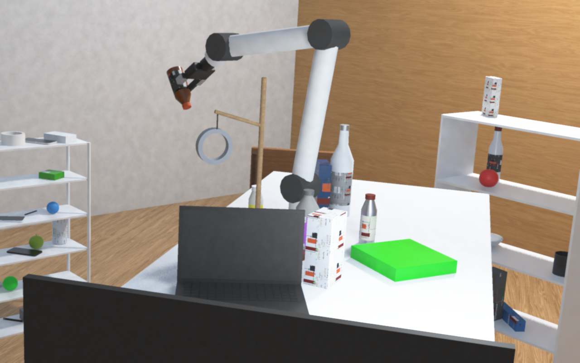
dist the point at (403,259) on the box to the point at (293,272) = 0.33 meters
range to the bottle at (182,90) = 2.69 meters
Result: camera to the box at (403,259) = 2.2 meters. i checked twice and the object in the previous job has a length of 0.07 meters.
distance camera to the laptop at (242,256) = 2.01 meters
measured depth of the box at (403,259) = 2.2 meters
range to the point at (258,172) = 2.38 meters
